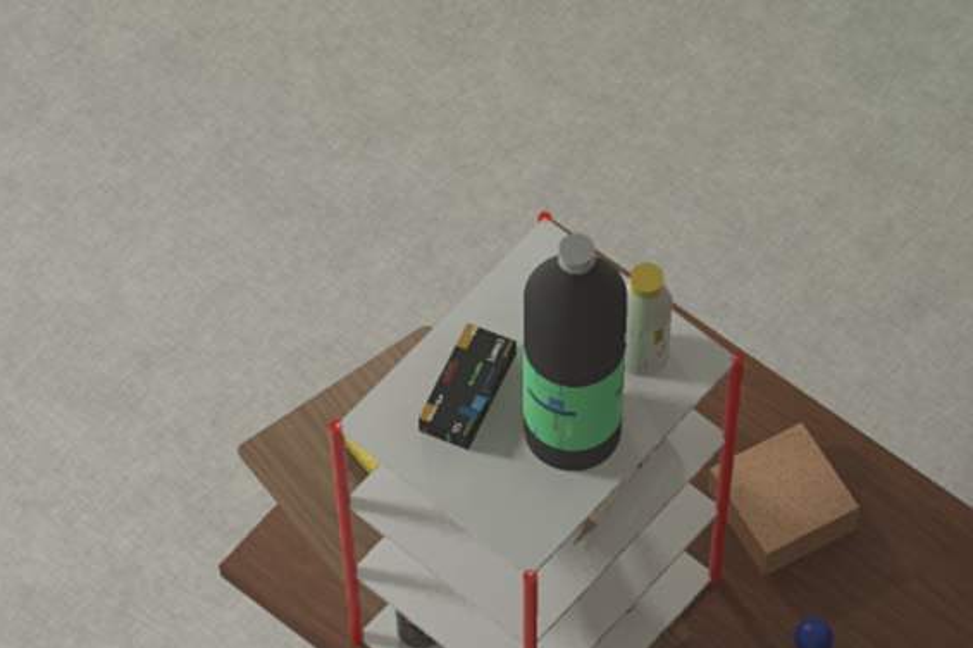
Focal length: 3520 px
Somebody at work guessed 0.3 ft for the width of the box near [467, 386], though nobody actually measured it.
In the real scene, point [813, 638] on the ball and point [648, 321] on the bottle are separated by 1.8 ft, point to point.
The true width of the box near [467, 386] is 0.2 ft.
